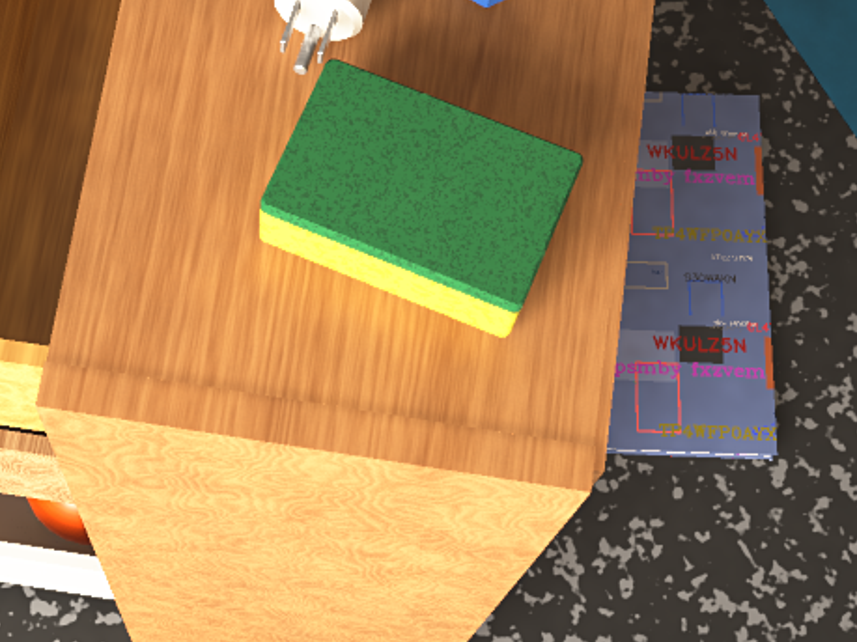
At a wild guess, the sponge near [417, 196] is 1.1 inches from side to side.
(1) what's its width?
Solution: about 2.4 inches
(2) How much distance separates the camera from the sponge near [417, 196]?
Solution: about 18.7 inches
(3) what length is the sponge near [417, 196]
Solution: about 3.4 inches
